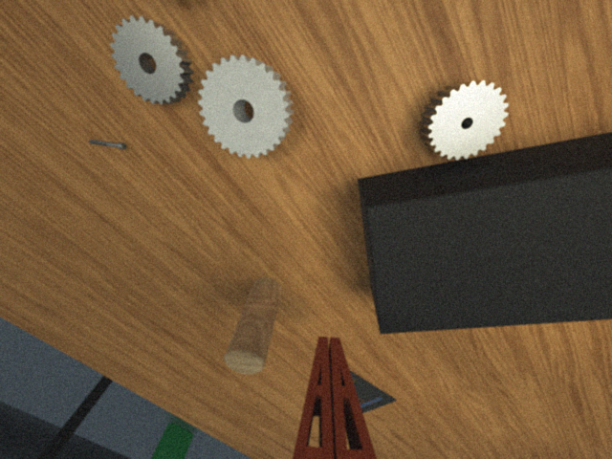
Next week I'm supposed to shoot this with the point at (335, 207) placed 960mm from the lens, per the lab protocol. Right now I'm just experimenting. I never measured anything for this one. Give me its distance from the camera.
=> Roughly 168mm from the viewpoint.
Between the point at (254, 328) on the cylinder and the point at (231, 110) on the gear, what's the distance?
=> Estimated: 135mm.
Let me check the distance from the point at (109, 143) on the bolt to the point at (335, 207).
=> ~154mm
